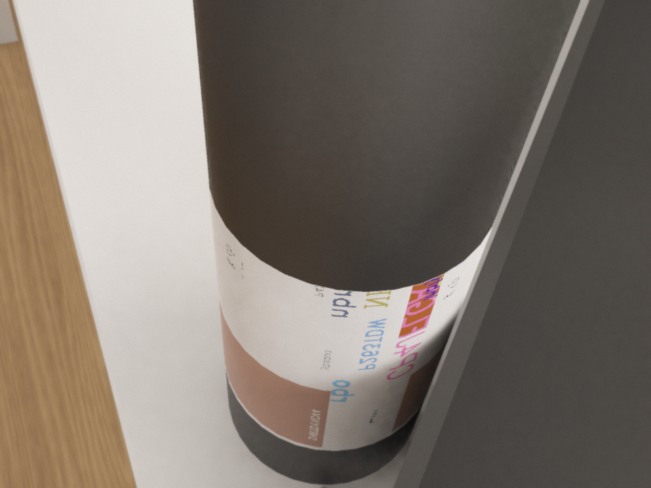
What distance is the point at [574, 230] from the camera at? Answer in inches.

Roughly 16.6 in

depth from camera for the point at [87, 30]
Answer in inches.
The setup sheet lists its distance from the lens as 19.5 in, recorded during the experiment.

19.5 in

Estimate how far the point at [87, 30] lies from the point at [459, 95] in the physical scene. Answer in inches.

Roughly 15.6 in

